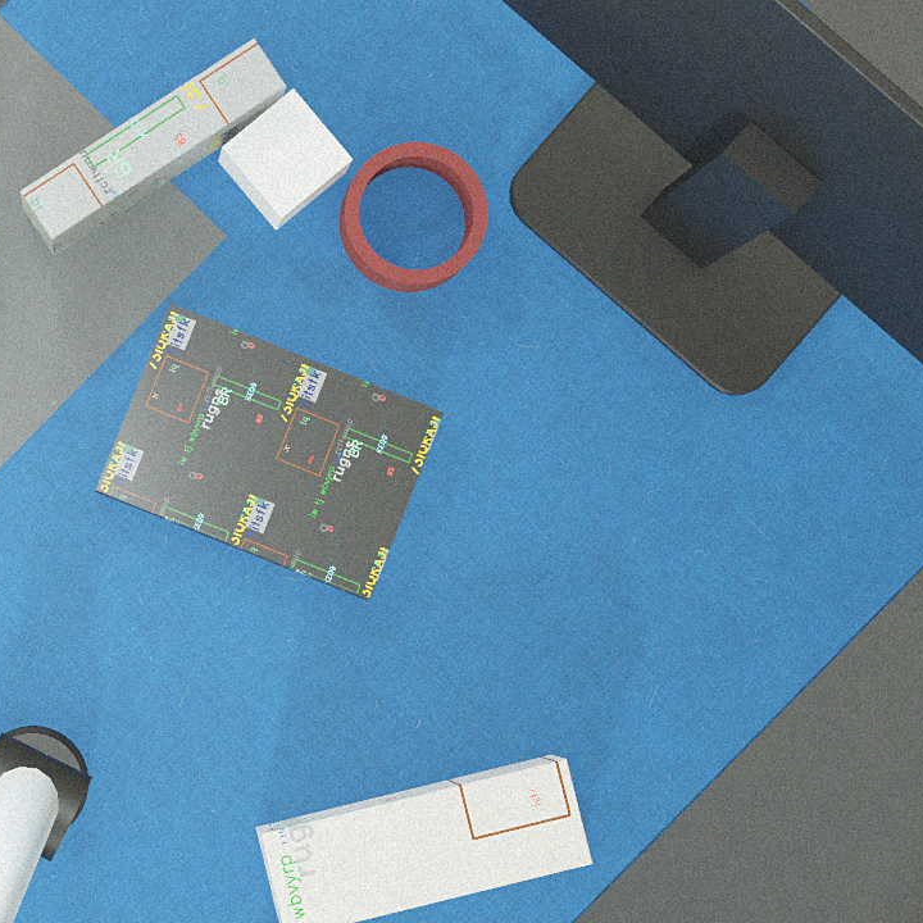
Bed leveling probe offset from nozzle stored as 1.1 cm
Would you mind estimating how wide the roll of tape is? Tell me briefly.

Looks like 10 cm.

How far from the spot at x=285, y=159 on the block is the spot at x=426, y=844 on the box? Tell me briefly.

46 cm or so.

